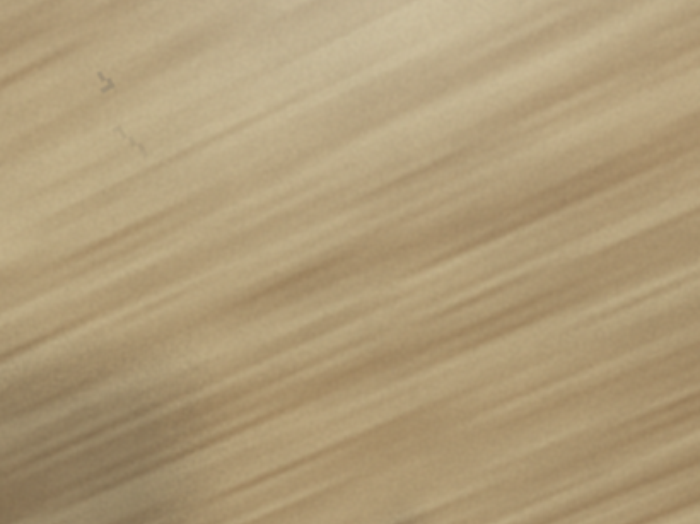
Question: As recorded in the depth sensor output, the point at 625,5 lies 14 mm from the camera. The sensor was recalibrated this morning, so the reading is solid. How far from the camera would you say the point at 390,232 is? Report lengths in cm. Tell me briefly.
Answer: Close to 14.7 cm.

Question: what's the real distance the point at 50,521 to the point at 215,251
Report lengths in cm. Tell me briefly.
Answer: roughly 5.8 cm

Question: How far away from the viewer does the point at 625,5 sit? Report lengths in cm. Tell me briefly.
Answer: About 13.6 cm, going by the photo. Is 14 mm a typo?

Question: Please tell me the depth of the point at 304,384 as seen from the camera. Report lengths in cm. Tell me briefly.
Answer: Approximately 15.6 cm.

